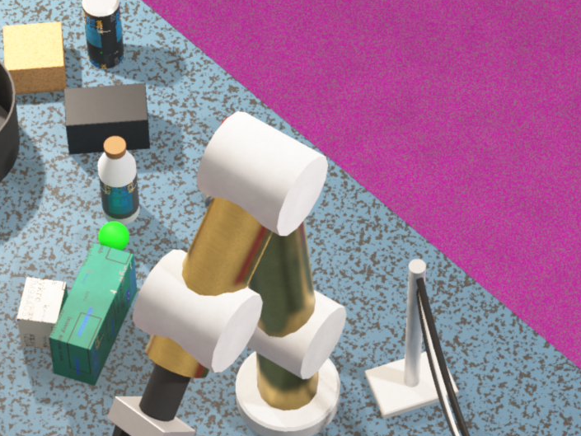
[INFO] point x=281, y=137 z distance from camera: 3.5 m.
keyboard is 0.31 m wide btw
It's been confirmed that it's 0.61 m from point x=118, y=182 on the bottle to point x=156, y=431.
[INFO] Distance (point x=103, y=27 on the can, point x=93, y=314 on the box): 0.48 m.
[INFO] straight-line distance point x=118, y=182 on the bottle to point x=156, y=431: 0.61 m.
